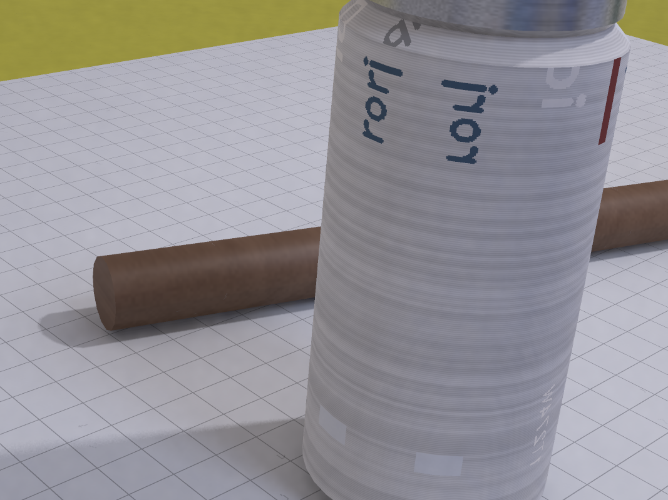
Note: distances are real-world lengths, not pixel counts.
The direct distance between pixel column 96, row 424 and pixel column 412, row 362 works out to 0.109 m.
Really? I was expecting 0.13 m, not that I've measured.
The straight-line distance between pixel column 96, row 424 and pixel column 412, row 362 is 0.109 m.
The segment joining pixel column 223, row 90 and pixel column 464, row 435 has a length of 0.384 m.
